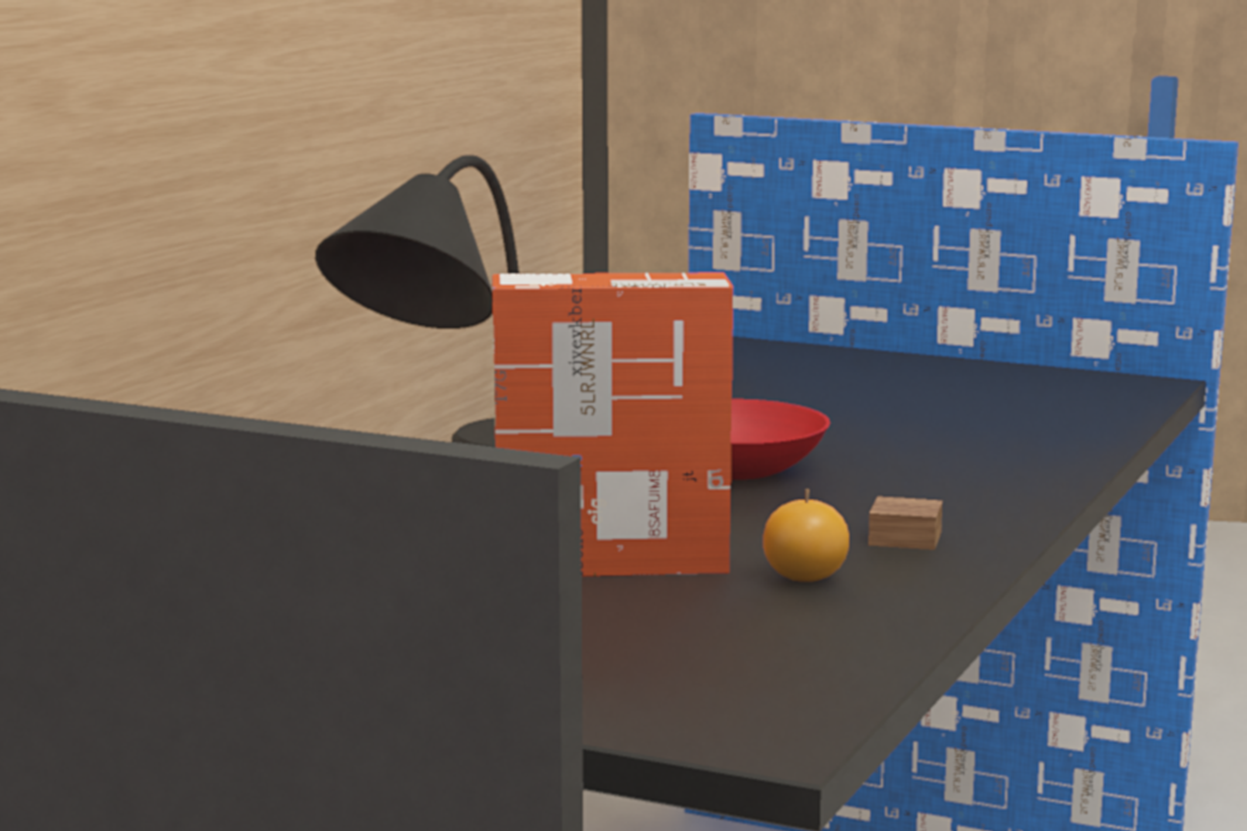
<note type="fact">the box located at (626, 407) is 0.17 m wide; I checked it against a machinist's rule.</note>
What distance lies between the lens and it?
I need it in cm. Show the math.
Real size = 17.0 cm (as stated)
Endpoints: (496, 424), (730, 424)
Apparent size = 730 − 496 = 234 px
Focal length ≈ 2160 px
Distance from the camera = focal length × real size ÷ apparent size = 2160 × 17.0 ÷ 234 = 156.9 cm
